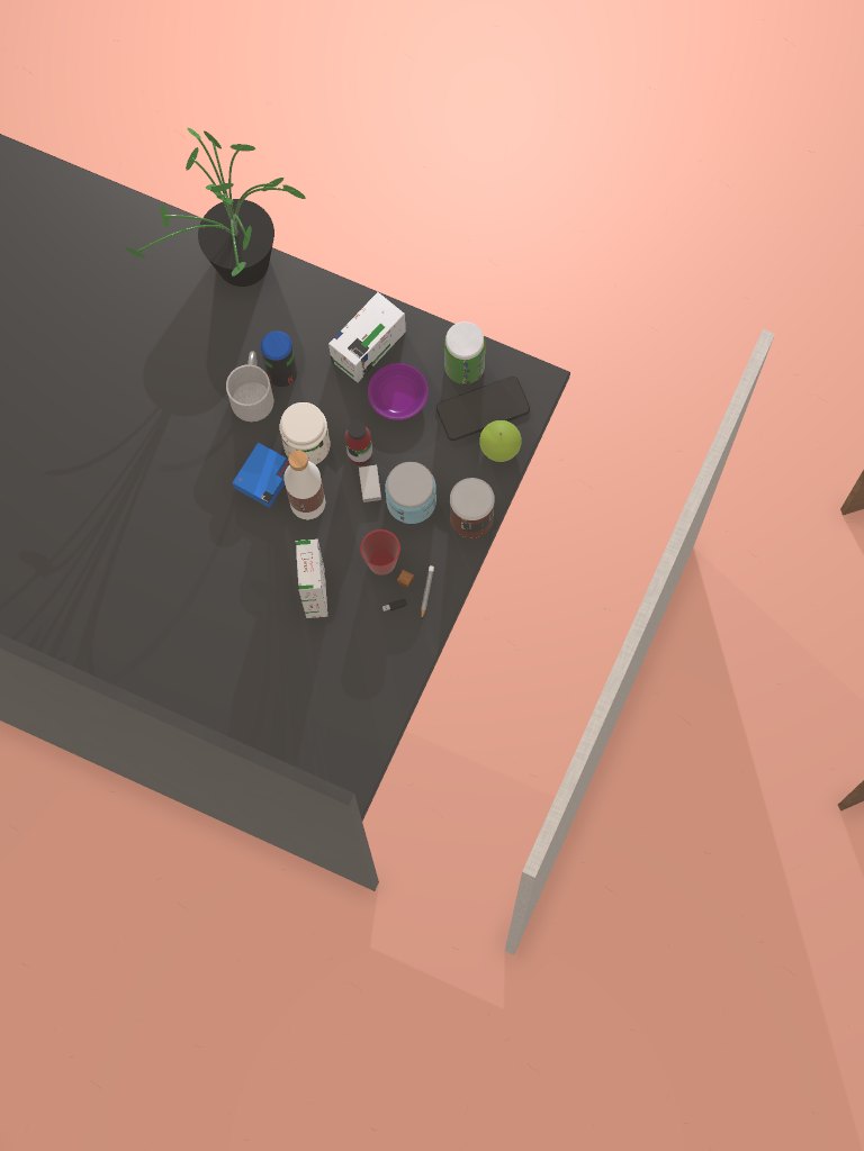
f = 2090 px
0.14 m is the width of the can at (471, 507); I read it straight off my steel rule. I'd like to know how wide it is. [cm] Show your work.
Actual size = 14.0 cm (your figure)
Answer: 14.0 cm
